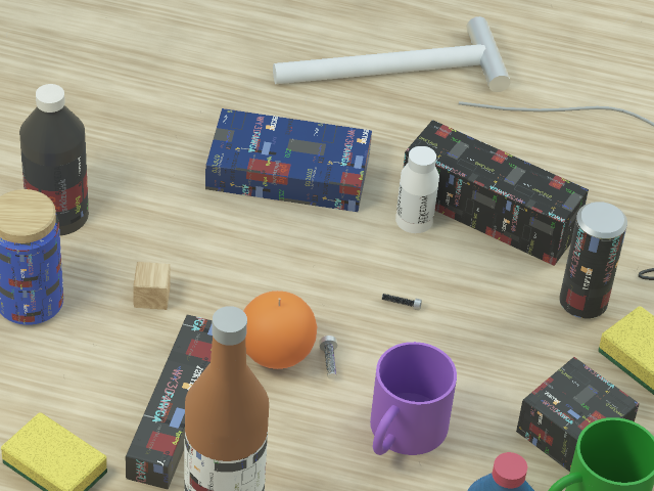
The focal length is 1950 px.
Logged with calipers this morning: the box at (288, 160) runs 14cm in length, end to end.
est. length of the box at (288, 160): 14cm
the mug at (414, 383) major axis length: 9cm
